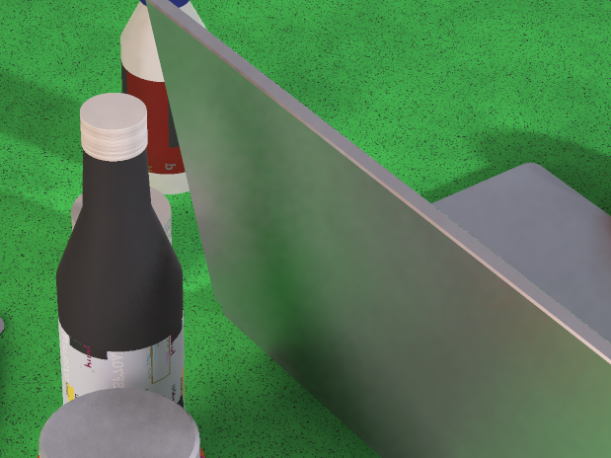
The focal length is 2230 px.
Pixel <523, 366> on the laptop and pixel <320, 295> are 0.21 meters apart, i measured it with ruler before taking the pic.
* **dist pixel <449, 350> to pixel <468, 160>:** 0.442 meters
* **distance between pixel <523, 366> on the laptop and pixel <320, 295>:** 0.21 meters
